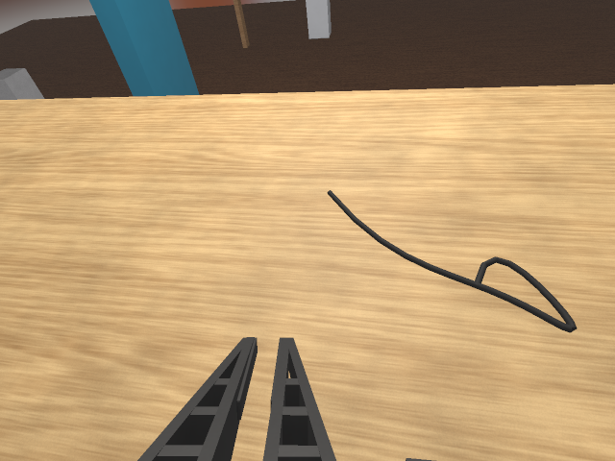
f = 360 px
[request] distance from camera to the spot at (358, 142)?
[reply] Looks like 385 mm.
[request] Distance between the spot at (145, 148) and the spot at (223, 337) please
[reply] The distance is about 284 mm.
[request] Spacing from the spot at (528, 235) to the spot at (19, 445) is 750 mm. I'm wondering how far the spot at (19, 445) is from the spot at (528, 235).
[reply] Straight line: 750 mm.
